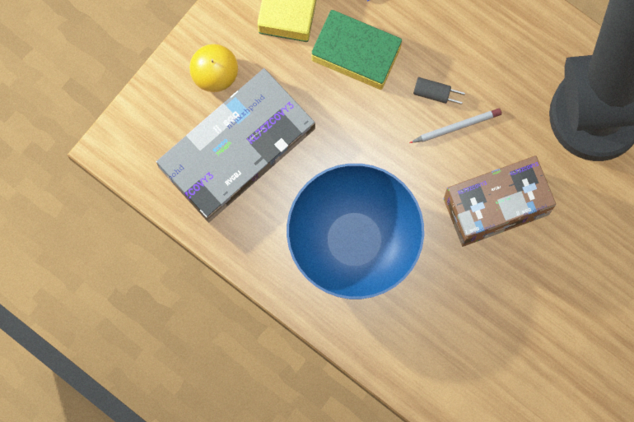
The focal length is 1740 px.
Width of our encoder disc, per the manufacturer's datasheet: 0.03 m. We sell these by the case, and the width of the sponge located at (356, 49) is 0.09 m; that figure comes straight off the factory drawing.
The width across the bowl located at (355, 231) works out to 0.21 m.
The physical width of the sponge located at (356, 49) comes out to 0.09 m.
